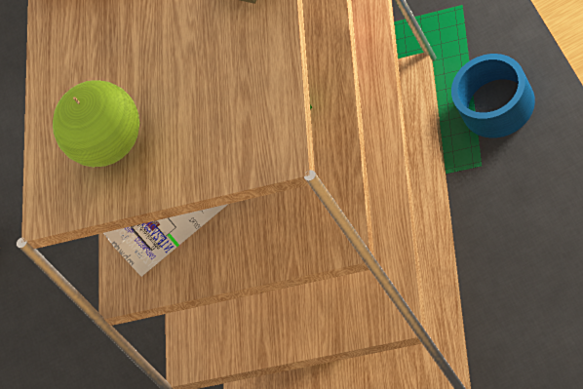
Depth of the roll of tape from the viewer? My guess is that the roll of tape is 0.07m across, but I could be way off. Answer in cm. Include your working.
Actual size ≈ 9.2 cm
Endpoints: (459, 112), (527, 78)
Size in the image = √((527 - 459)² + (112 - 78)²) = 76 px
Focal length ≈ 1940 px
Distance from the camera = focal length · actual size / size in the image = 1940 · 9.2 / 76 = 234.8 cm
